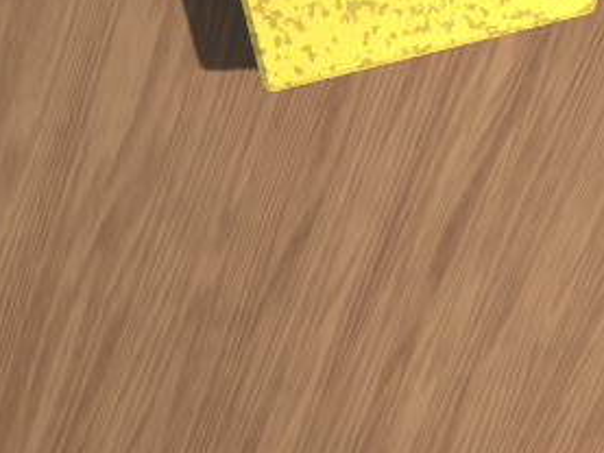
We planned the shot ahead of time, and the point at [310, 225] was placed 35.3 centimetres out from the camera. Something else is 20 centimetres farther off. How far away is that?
It works out to 55.3 centimetres.
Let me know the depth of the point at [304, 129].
34.5 centimetres.
